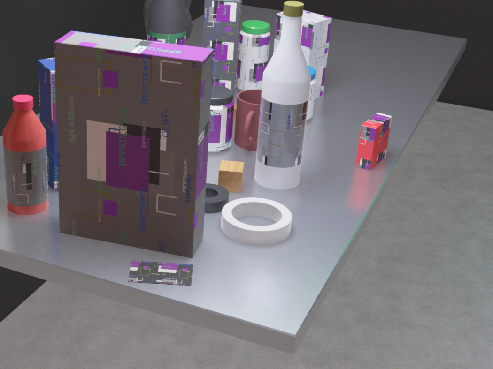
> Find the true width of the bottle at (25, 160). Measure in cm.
About 6 centimeters
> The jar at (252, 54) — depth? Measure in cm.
About 180 centimeters
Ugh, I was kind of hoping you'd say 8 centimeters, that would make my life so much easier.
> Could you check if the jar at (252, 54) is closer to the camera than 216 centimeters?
Yes
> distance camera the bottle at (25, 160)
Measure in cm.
About 130 centimeters
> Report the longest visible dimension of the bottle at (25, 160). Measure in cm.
About 19 centimeters
